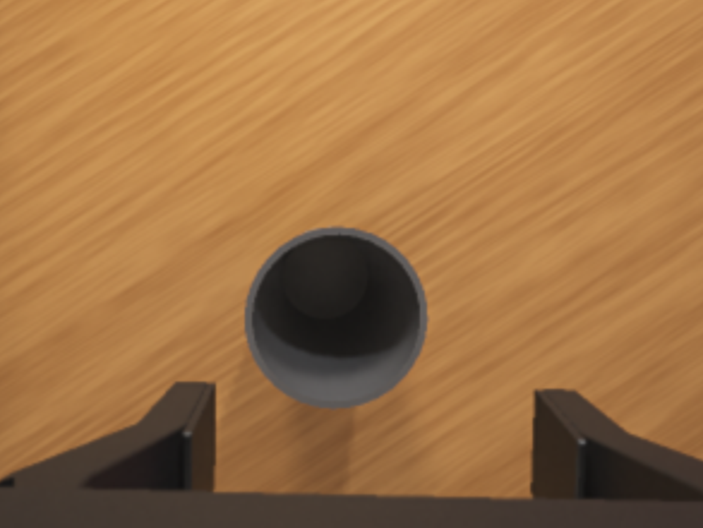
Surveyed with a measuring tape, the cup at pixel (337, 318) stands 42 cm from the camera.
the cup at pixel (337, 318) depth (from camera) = 42 cm.
